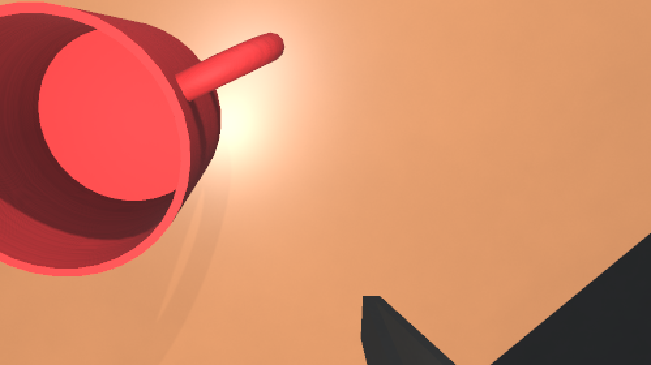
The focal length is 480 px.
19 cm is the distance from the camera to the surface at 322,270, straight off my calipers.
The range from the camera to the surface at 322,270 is 19 cm.
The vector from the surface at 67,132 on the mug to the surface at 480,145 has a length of 15 cm.
